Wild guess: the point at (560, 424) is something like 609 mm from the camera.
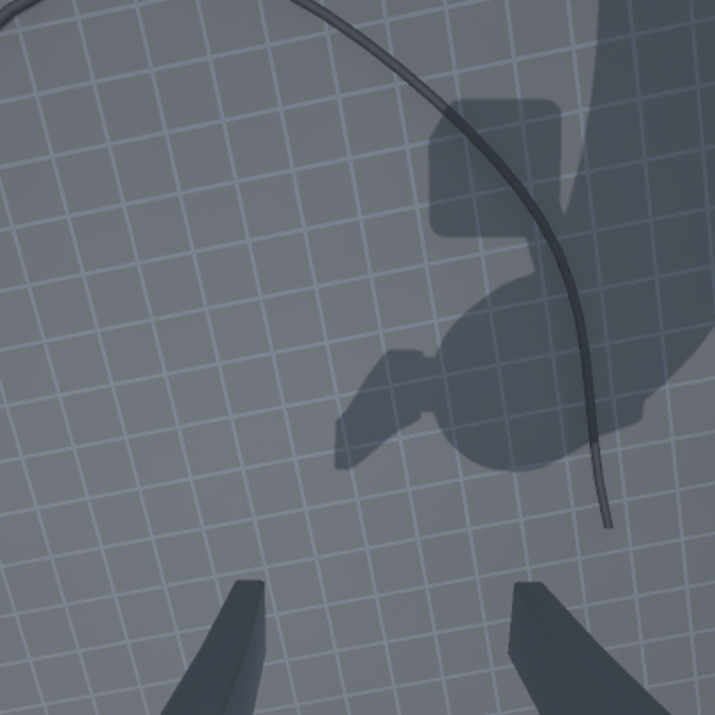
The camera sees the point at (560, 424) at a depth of 209 mm.
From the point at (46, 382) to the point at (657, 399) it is 266 mm.
